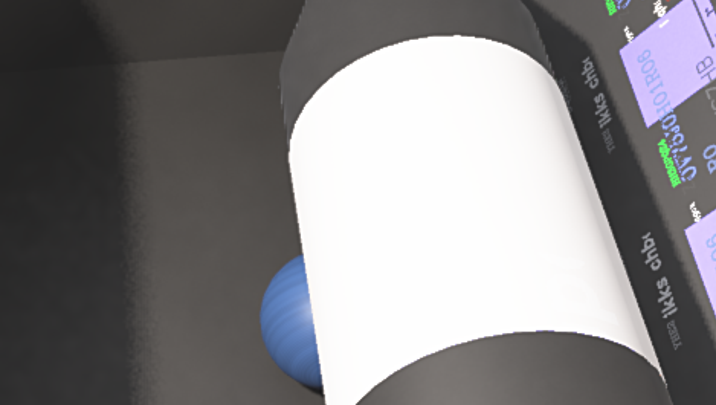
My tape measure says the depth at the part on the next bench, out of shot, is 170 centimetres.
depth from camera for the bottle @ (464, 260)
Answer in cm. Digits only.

24.2

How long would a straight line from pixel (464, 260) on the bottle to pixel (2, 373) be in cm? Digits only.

20.7

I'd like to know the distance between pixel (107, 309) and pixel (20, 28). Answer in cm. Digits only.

10.7

